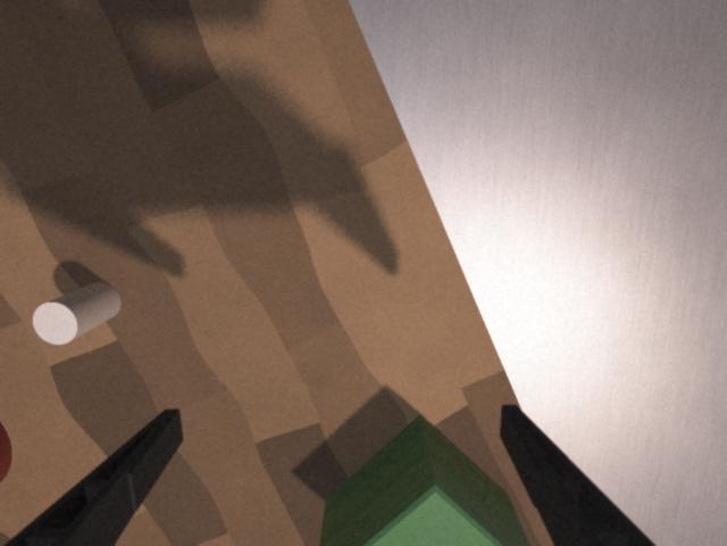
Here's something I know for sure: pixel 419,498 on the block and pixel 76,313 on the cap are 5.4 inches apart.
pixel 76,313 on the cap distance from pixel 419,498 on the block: 5.4 inches.
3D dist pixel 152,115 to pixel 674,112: 7.8 inches.
